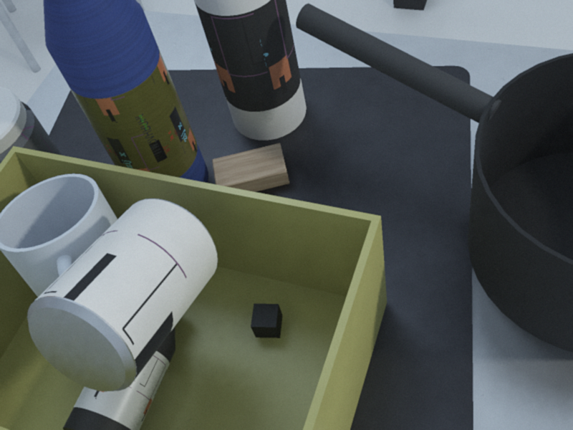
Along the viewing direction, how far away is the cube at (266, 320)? 49.8 centimeters, roughly.
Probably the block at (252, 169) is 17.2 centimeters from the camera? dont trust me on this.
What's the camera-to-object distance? Looks like 59.5 centimeters.
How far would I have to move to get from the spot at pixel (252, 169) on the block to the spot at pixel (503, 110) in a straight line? Looks like 22.5 centimeters.
